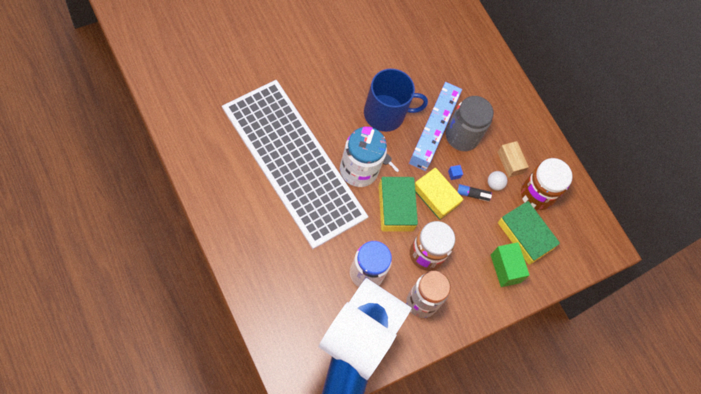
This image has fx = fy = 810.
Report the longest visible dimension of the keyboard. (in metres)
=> about 0.36 m
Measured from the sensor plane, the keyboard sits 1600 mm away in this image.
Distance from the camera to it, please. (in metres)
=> 1.6 m
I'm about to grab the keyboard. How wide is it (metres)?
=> about 0.13 m
